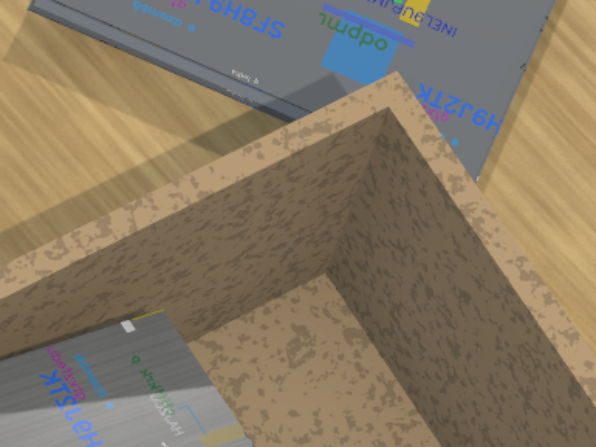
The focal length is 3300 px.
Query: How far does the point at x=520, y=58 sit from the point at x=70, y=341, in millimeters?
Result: 231
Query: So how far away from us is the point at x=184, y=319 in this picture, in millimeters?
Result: 1044
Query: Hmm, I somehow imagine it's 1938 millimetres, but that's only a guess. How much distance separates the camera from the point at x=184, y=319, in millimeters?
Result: 1044
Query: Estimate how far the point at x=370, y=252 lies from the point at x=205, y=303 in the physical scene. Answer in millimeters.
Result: 55
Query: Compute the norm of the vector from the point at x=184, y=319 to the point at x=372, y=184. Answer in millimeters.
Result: 77
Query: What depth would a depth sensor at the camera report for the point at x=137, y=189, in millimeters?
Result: 1092
